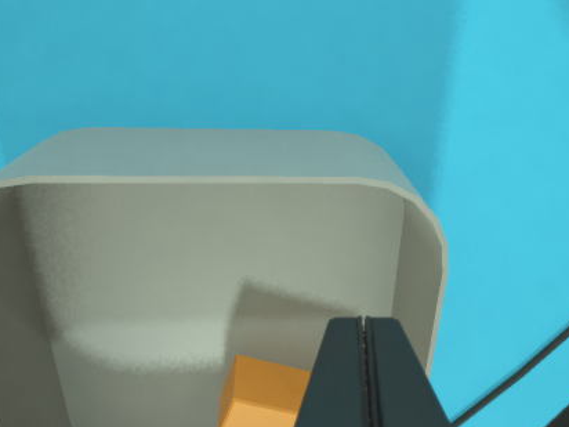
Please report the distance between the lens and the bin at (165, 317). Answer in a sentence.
The scene depth at the bin at (165, 317) is 21.8cm.
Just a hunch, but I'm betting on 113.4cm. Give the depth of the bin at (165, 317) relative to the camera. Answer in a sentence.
Seen from the camera, the bin at (165, 317) lies at a depth of 21.8cm.
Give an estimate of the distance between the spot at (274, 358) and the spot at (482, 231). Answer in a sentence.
The straight-line distance between the spot at (274, 358) and the spot at (482, 231) is 10.9cm.
